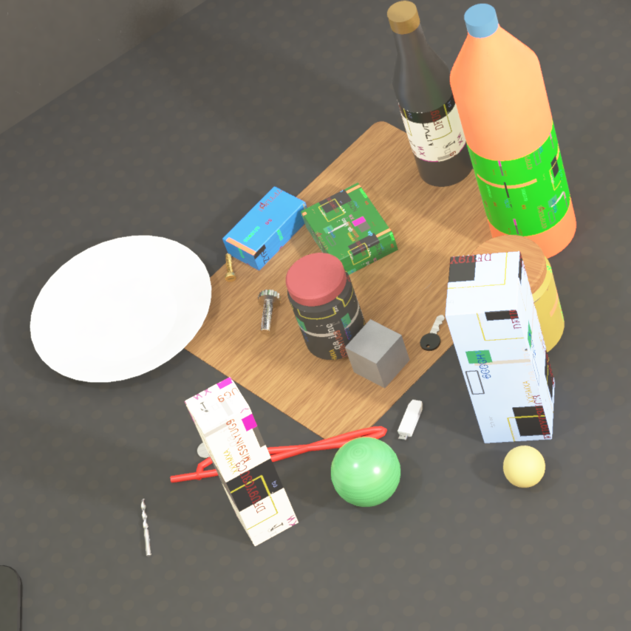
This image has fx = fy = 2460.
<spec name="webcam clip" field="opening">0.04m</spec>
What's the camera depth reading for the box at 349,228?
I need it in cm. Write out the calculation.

Real span ≈ 7.3 cm
Opposite edges: (318, 246), (380, 214)
Span in the image = √((380 − 318)² + (246 − 214)²) = 70 px
Distance = focal length × real span / span in the image = 2460 × 7.3 / 70 = 256.5 cm
